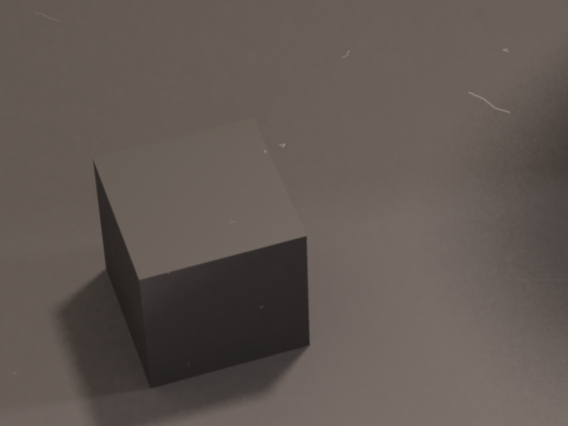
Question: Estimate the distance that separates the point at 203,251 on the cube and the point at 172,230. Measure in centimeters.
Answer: 0.9

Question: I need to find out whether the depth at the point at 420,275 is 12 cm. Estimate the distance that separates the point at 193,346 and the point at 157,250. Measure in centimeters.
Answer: 2.9

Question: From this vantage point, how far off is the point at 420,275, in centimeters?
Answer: 60.7

